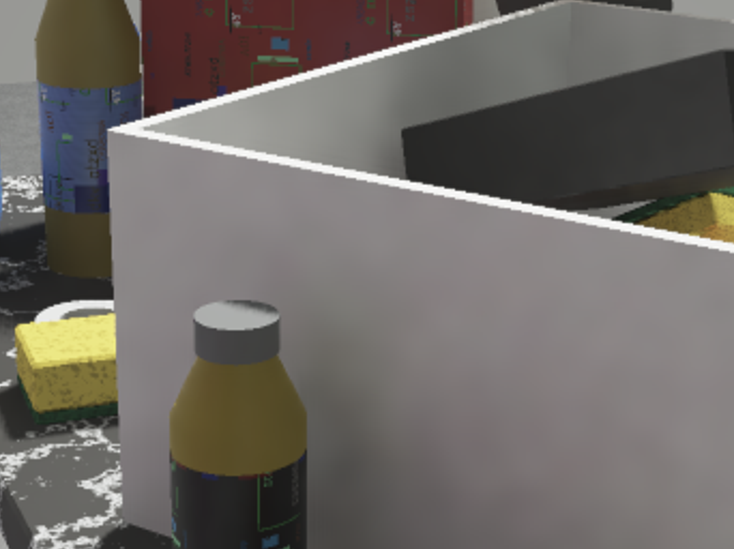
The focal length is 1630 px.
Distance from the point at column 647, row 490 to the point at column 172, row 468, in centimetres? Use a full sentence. In the real scene, the point at column 172, row 468 and the point at column 647, row 490 are separated by 16.9 centimeters, point to point.
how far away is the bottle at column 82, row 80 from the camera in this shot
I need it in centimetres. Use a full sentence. The bottle at column 82, row 80 sits 94.9 centimeters from the camera.
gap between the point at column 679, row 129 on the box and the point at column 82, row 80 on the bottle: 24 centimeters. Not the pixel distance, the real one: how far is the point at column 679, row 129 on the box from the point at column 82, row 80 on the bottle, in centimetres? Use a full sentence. The point at column 679, row 129 on the box and the point at column 82, row 80 on the bottle are 24 centimeters apart.
